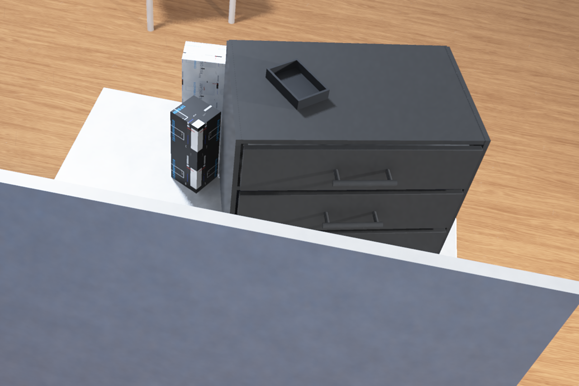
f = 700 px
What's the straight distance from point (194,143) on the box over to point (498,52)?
approx. 2.366 metres

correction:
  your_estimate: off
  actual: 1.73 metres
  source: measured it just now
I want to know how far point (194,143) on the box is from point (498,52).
1.73 metres

